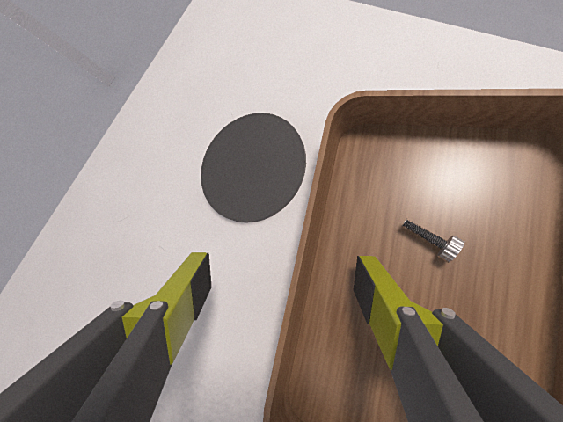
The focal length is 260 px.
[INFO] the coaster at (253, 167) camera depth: 8 in.
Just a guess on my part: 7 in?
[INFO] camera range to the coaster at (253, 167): 8 in.
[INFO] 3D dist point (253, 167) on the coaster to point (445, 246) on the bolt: 5 in.
